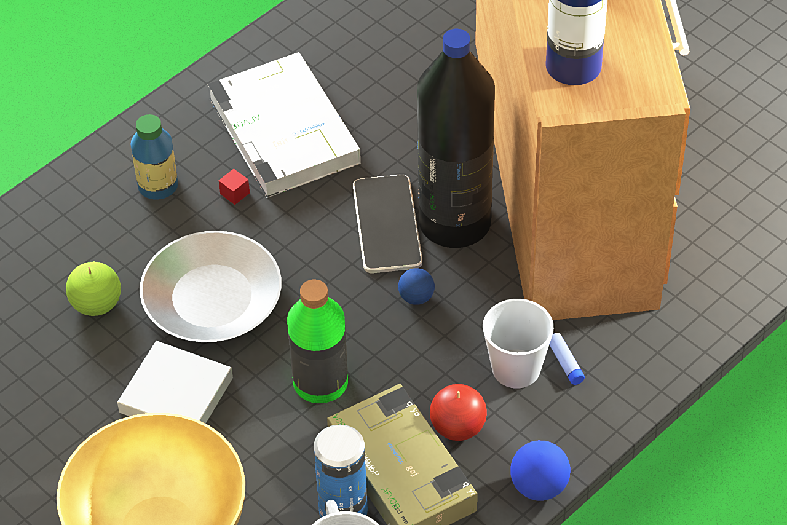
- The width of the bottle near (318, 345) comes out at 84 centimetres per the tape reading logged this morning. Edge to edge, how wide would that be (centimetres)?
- I think there's been a mix-up: it looks like 6 centimetres, not 84 centimetres.
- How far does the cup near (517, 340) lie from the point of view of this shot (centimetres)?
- About 246 centimetres.
